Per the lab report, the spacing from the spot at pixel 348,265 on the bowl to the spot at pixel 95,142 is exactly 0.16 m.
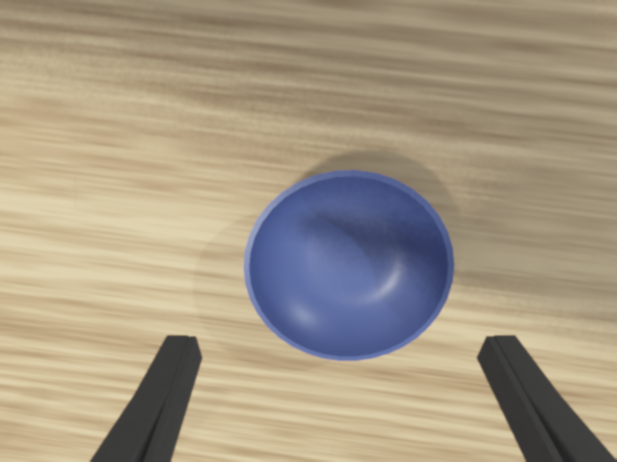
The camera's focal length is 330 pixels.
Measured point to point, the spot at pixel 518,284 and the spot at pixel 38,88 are 0.294 m apart.
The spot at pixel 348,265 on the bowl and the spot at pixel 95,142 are 0.16 m apart.
